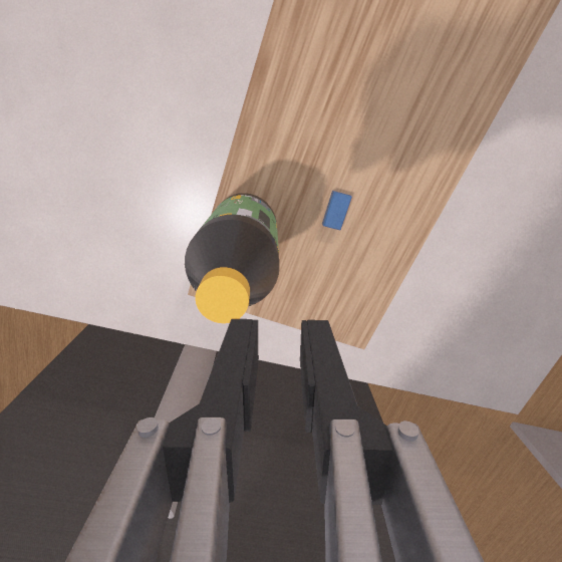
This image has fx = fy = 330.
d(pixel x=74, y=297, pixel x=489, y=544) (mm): 2771
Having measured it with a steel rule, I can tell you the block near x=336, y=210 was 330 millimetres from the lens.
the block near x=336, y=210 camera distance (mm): 330
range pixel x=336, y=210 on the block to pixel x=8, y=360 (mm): 1670
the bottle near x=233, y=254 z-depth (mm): 203
